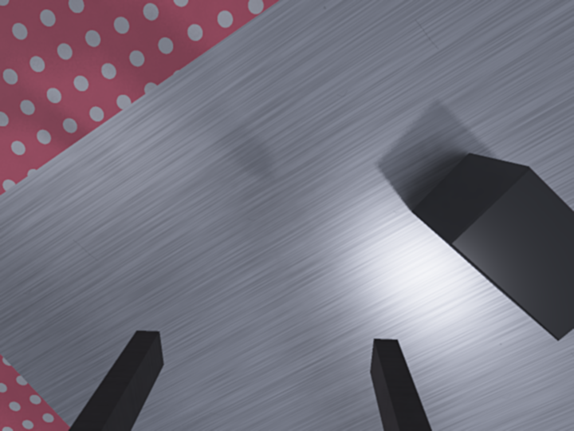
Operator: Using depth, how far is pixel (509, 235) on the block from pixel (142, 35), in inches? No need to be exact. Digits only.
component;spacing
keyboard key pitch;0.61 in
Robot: 8
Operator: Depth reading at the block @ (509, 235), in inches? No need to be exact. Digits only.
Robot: 6
